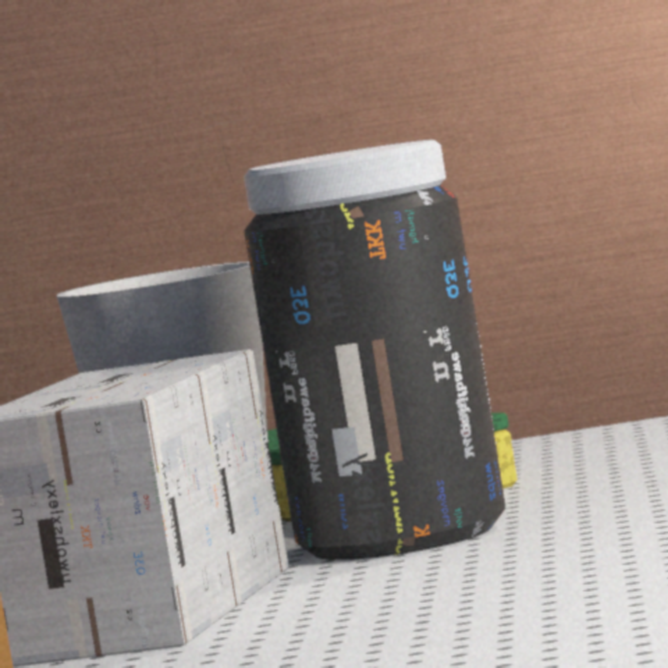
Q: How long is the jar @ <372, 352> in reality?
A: about 13.4cm
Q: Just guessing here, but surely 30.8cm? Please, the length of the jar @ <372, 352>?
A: about 13.4cm
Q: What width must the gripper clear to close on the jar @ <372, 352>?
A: about 7.2cm
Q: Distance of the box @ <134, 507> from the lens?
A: about 100.6cm
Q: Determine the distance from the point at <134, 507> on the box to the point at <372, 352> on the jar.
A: about 13.4cm
